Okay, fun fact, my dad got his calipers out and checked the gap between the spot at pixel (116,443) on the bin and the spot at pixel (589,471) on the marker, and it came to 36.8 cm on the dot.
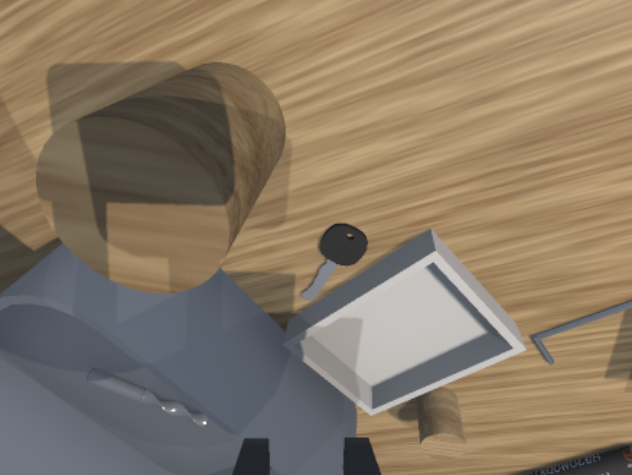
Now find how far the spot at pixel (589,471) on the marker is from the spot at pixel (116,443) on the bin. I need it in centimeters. Based on your figure, 36.8 cm.
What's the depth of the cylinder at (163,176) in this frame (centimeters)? The depth is 10.6 cm.
